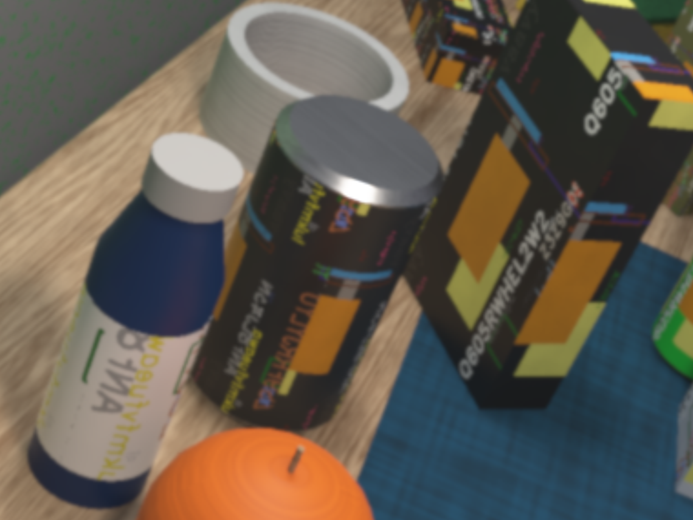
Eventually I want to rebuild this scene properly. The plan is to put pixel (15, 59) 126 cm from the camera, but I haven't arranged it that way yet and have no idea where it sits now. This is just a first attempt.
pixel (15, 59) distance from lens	103 cm.
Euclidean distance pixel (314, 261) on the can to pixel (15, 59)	48 cm.
